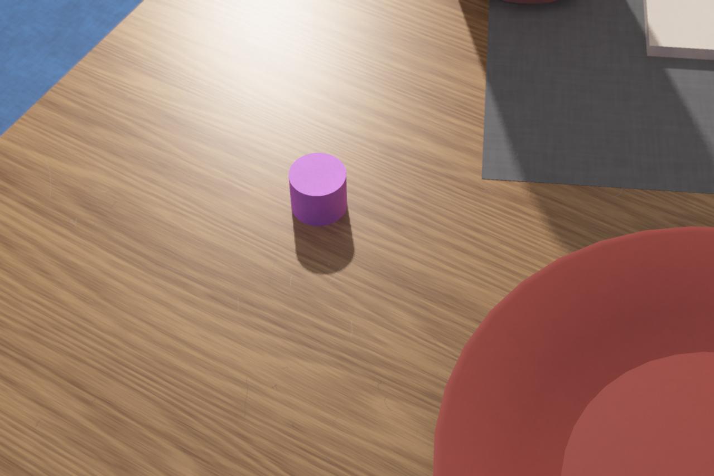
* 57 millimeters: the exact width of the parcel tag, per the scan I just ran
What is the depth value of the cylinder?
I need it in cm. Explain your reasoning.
Physical size: about 2.4 cm
Endpoints: (290, 190), (346, 188)
Size in the image = sqrt((346 - 290)^2 + (190 - 188)^2) = 56 px
Focal length: about 1180 px
Depth = focal length * physical size / size in the image = 1180 * 2.4 / 56 = 50.6 cm
